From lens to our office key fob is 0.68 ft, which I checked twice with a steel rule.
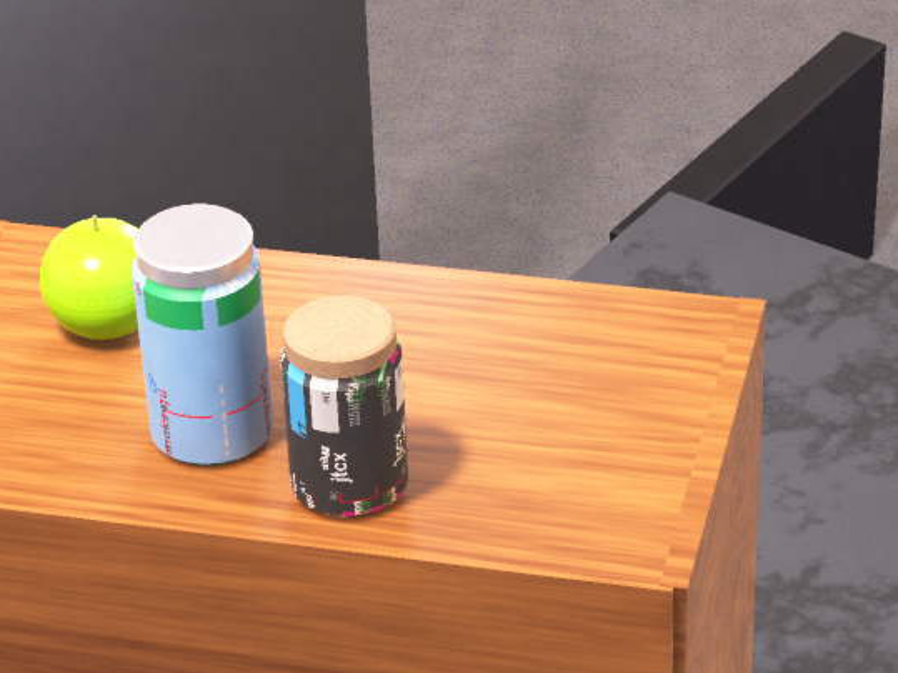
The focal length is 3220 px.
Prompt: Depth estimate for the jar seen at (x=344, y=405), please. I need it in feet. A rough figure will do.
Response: 6

